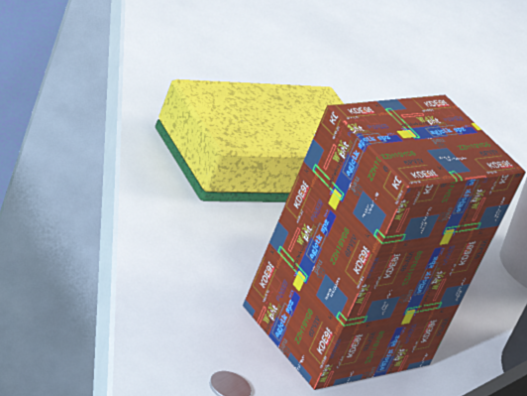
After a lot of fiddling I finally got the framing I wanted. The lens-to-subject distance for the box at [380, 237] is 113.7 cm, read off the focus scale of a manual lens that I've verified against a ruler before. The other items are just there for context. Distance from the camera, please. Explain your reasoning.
Depth: about 113.7 cm (given)
No estimate is needed, so the answer is 113.7 cm.
